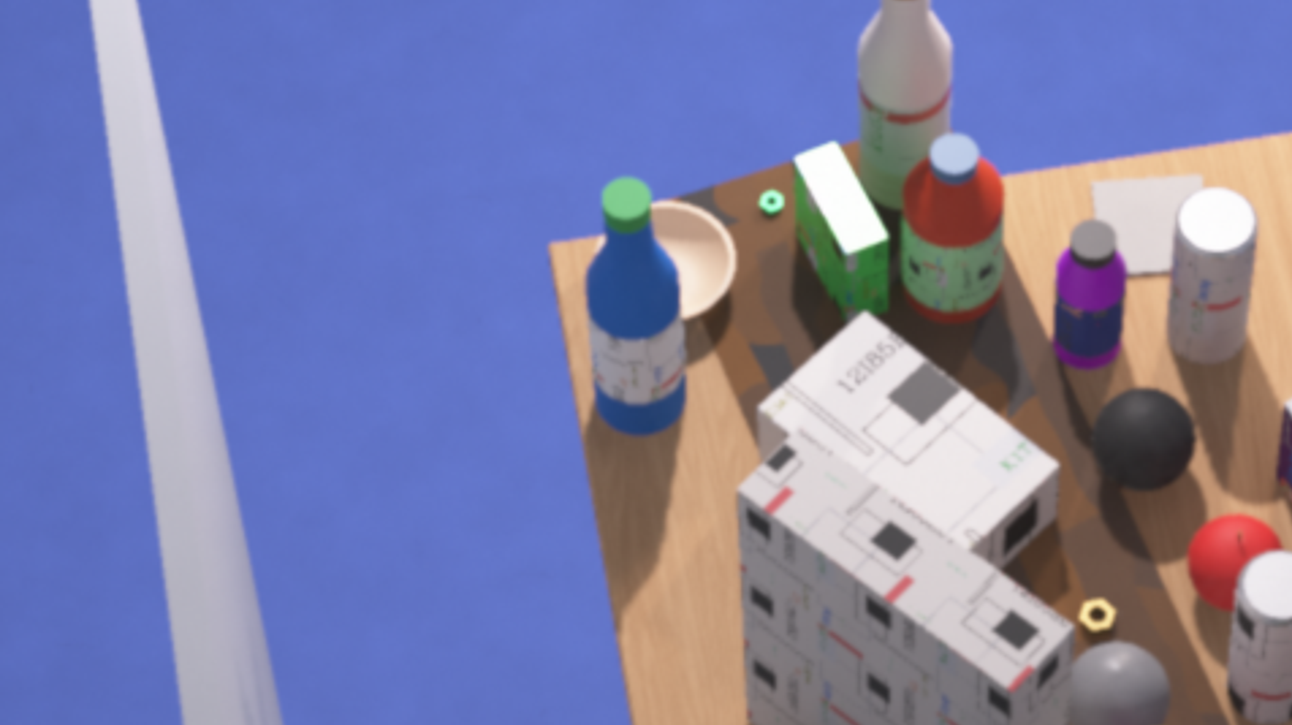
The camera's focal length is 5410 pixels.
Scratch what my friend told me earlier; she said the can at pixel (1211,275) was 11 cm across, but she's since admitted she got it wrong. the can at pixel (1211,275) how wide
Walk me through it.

Distance: about 343.2 cm
Endpoints: (1172, 272), (1253, 280)
Apparent size = sqrt((1253 - 1172)^2 + (280 - 272)^2) = 81 px
Real size = distance * apparent size / focal length = 343.2 * 81 / 5410 = 5.1 cm
